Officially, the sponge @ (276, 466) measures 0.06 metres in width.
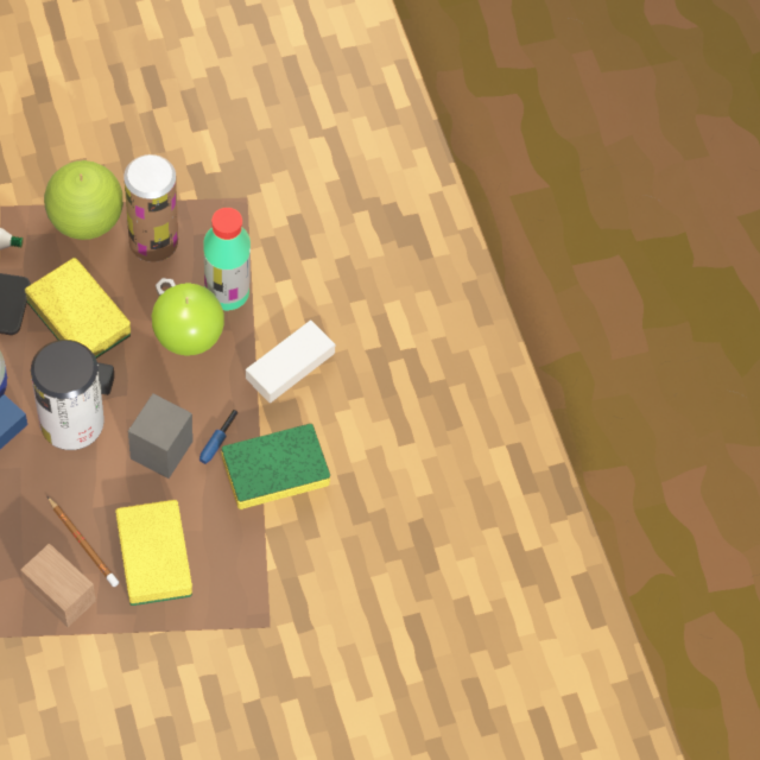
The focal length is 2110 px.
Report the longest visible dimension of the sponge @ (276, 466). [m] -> 0.09 metres.
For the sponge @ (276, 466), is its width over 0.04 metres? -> Yes
